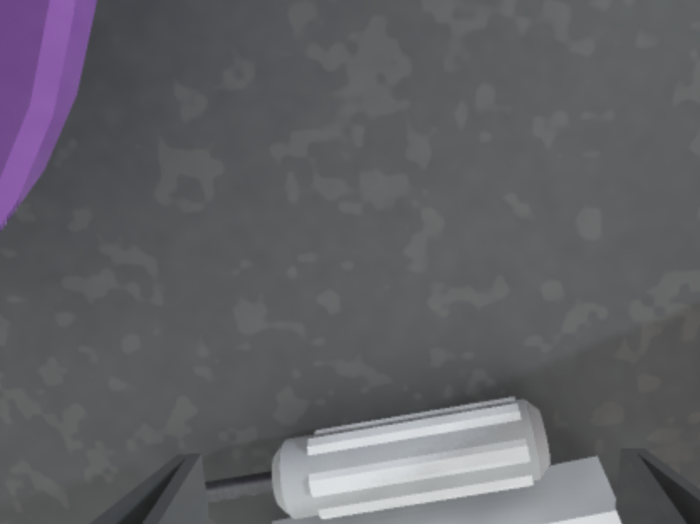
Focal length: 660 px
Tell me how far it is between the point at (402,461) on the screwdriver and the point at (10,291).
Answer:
Around 101 mm.
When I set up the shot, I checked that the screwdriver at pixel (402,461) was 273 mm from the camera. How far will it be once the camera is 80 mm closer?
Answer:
193 mm.
